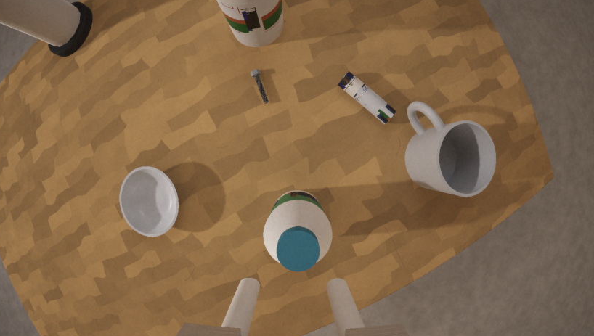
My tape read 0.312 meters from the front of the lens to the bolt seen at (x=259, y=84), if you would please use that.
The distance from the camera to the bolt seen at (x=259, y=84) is 0.312 meters.
